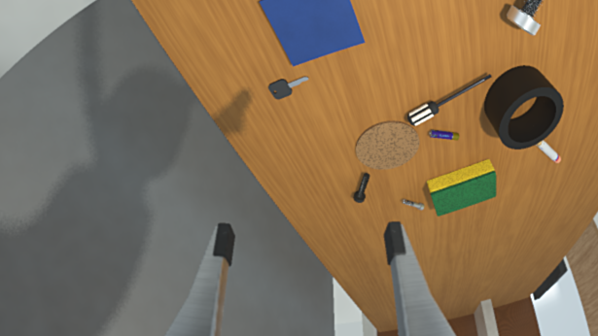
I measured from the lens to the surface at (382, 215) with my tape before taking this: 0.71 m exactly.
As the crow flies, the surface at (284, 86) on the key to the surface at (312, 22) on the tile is 0.113 m.
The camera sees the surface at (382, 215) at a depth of 0.71 m.
